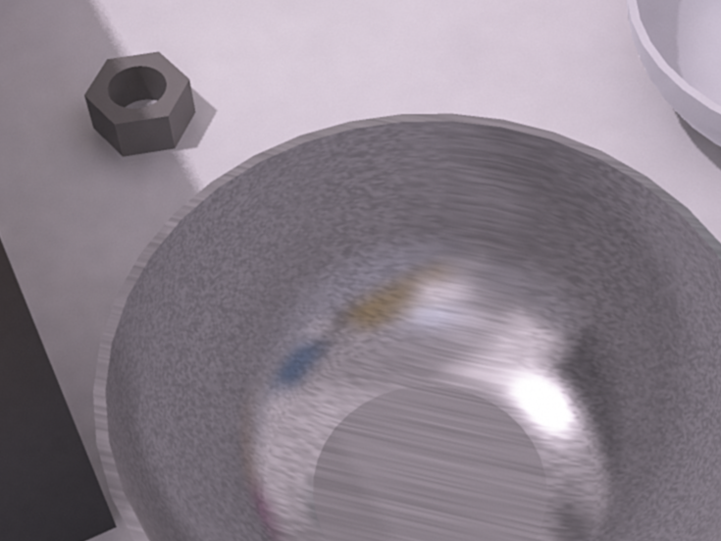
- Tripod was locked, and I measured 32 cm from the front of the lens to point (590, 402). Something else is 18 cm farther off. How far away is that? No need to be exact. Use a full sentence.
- That comes to 50 cm.
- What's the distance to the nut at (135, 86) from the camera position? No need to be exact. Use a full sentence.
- The scene depth at the nut at (135, 86) is 39 cm.
